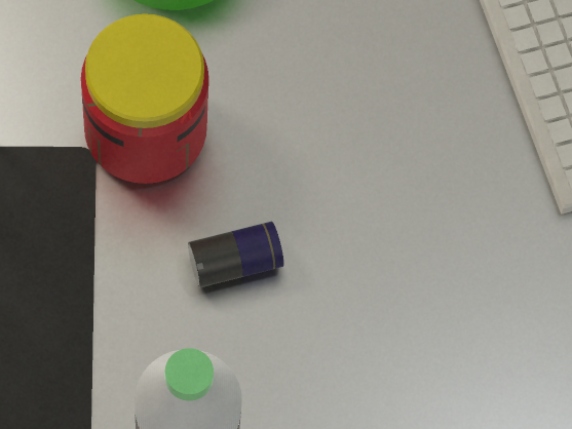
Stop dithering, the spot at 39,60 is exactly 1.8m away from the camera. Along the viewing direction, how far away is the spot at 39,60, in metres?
1.8
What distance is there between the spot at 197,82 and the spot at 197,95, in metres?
0.01
